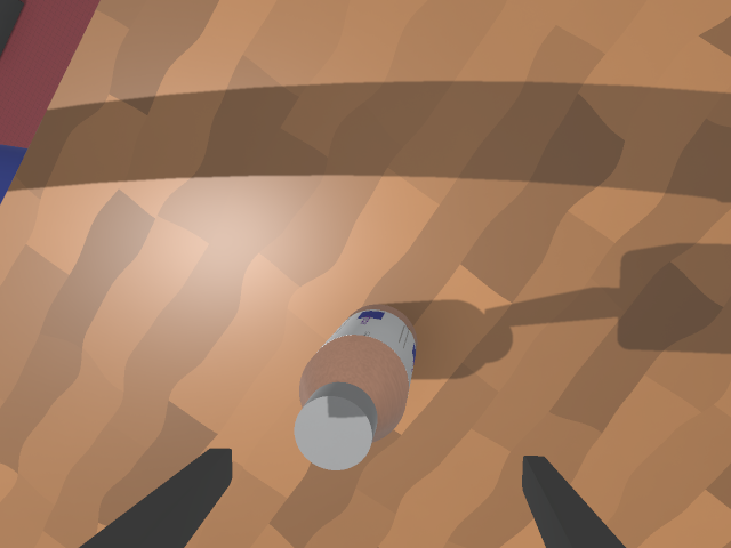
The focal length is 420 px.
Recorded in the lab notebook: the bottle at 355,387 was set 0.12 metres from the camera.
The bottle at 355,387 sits 0.12 metres from the camera.
